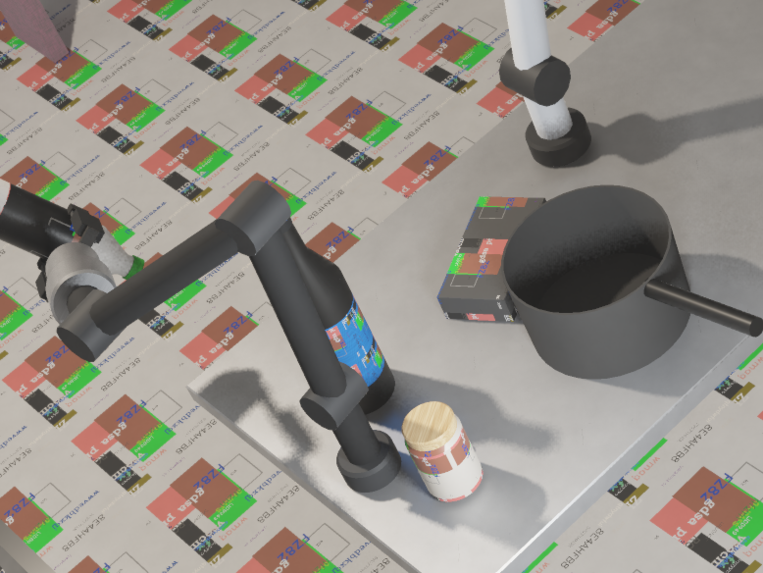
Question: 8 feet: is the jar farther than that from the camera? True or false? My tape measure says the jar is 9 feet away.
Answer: True

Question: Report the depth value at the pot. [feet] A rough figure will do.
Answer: 10 feet

